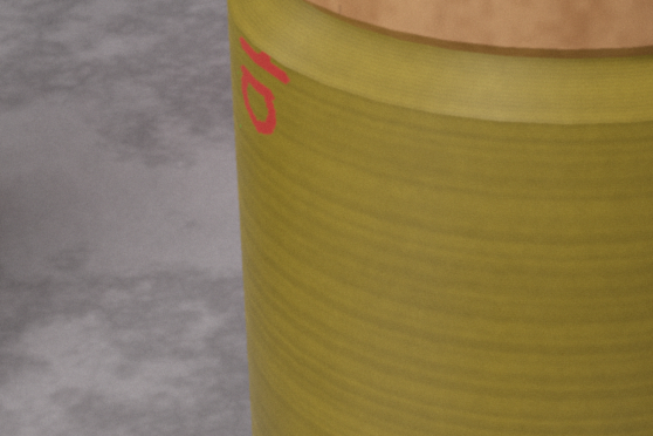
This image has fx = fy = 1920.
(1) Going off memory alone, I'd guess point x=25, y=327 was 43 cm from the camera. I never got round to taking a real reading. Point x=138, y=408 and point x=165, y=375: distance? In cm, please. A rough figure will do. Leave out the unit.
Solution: 1
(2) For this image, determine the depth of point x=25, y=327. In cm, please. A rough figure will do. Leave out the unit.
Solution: 34
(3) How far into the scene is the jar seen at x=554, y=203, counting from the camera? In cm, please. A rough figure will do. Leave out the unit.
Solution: 20
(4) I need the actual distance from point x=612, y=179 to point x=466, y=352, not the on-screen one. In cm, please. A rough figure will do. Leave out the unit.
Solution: 3
